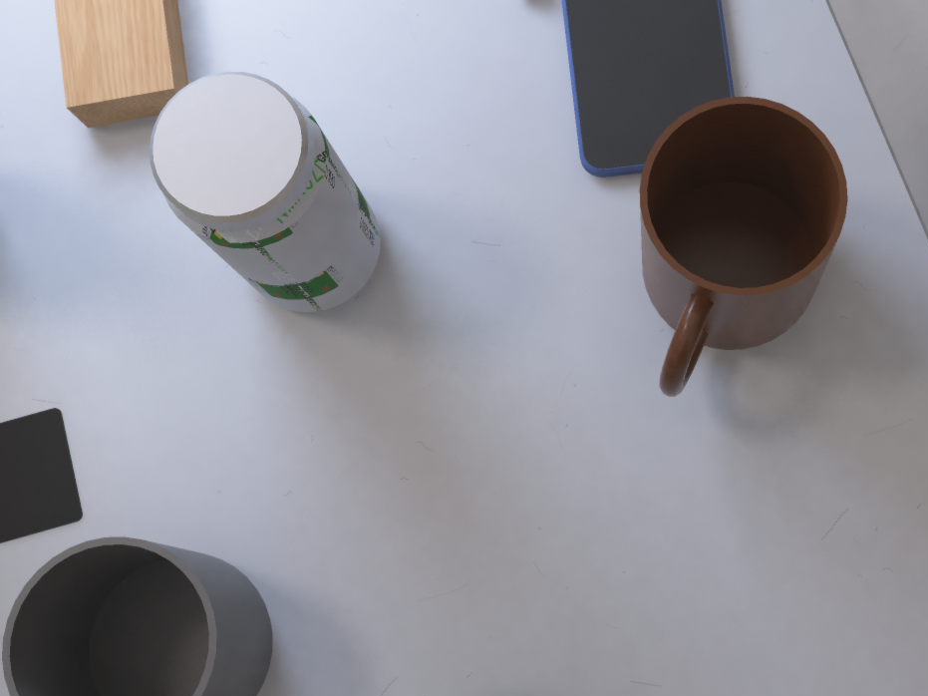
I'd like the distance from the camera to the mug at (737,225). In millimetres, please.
674 mm, roughly.
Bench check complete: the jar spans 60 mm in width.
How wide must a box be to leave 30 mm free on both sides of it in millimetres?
That would be 120 mm.
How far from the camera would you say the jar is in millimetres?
That's 515 mm.
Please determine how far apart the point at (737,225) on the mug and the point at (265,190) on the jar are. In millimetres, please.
I get 219 mm.
